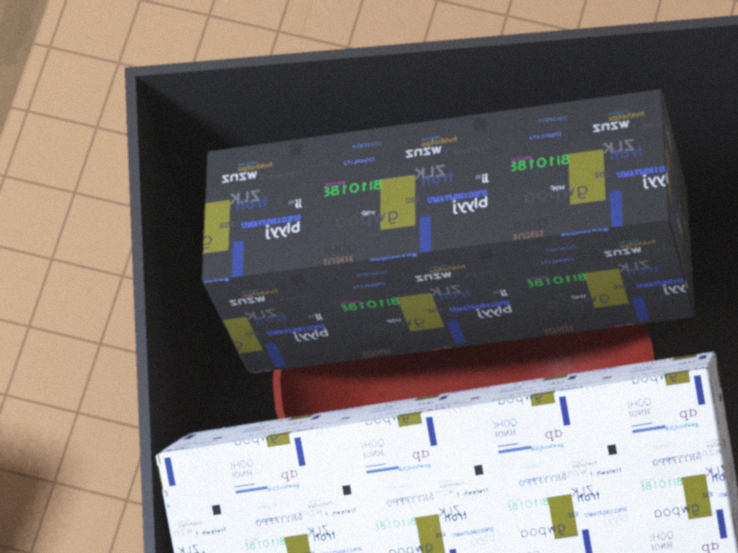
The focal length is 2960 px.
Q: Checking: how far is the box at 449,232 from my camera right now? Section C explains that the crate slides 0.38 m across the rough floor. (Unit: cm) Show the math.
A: Physical size ≈ 20.5 cm
Edges: (202, 263), (686, 201)
Apparent size = √((686 − 202)² + (263 − 201)²) = 488 px
Distance = focal length × physical size / apparent size = 2960 × 20.5 / 488 = 124.3 cm
